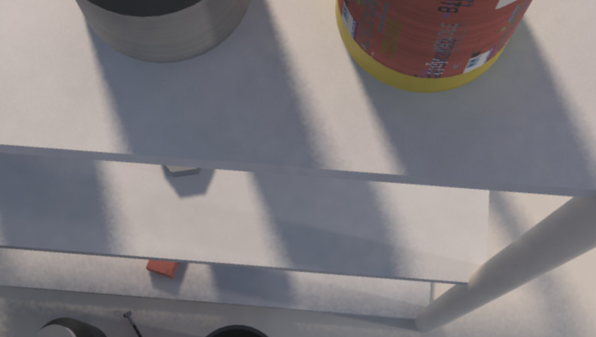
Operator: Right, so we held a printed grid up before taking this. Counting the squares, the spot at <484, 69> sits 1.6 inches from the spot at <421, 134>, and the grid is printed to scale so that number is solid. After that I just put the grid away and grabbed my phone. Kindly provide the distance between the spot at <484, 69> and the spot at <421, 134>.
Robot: 1.6 inches
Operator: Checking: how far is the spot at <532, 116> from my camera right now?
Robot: 17.2 inches
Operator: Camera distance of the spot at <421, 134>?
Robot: 17.1 inches
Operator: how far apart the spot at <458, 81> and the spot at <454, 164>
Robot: 1.5 inches
